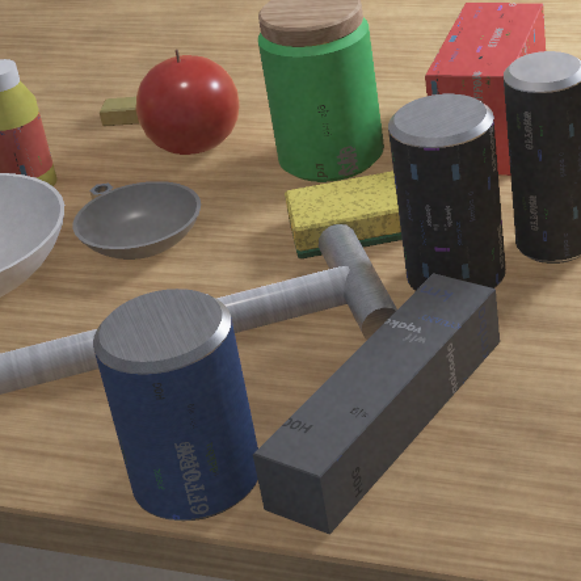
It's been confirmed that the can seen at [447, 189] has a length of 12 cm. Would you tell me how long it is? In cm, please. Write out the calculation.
True size ~ 12.0 cm (as stated)
So the length is 12.0 cm.
